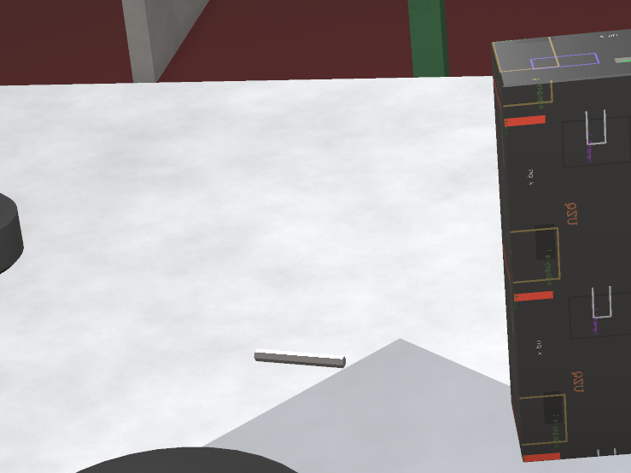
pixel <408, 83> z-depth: 147.7 cm
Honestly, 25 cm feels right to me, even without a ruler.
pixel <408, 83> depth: 147.7 cm
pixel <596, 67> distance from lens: 92.7 cm
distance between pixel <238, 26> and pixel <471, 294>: 275.5 cm
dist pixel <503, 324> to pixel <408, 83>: 37.4 cm
